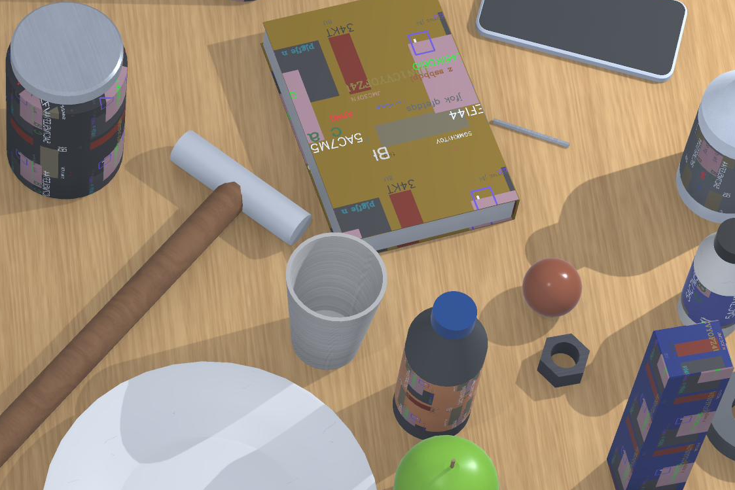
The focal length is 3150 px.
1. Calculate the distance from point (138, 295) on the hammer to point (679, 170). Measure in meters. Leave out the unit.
0.42
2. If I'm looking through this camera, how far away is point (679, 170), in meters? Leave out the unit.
2.32
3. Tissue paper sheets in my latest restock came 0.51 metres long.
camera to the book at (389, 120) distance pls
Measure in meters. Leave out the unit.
2.3
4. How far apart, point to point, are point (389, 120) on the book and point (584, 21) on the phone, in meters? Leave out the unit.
0.19
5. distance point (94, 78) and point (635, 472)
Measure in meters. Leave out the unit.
0.46
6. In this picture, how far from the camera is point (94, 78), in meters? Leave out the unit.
2.16
